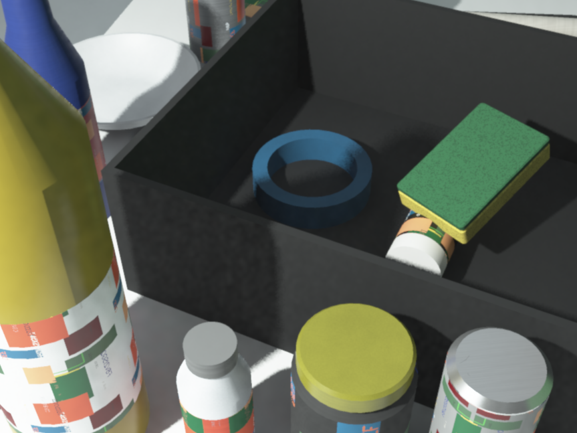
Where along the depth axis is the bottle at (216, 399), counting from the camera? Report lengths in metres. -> approximately 0.447 metres
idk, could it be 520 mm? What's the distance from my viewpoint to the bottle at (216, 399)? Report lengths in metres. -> approximately 0.447 metres
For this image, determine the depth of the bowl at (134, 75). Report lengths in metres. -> approximately 0.811 metres
